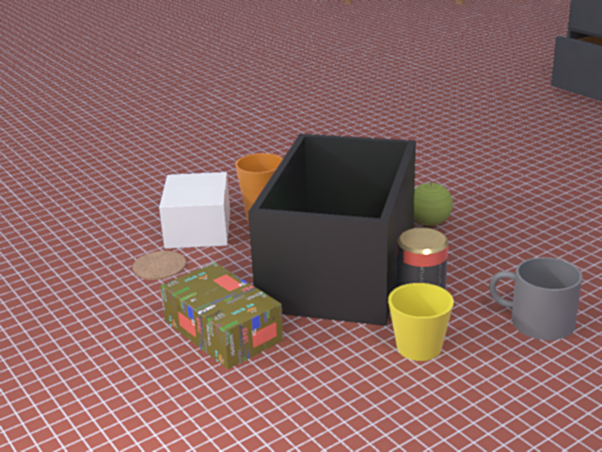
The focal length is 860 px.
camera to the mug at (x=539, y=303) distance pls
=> approx. 119.5 cm
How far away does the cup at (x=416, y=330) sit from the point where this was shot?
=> approx. 115.3 cm
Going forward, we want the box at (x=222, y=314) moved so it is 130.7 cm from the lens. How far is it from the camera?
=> approx. 119.1 cm
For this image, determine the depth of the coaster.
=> approx. 143.5 cm
